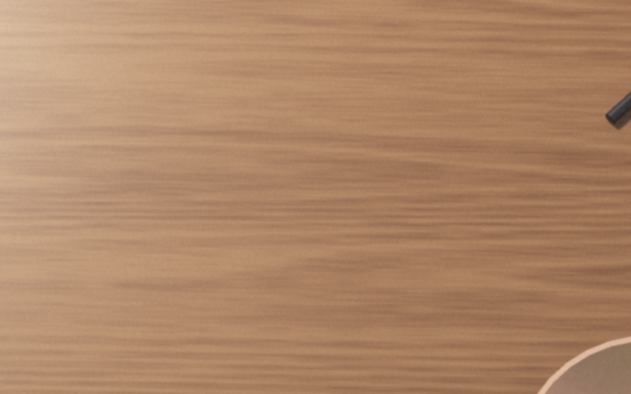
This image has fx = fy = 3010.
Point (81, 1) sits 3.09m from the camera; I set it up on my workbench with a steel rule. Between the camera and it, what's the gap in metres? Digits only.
3.09

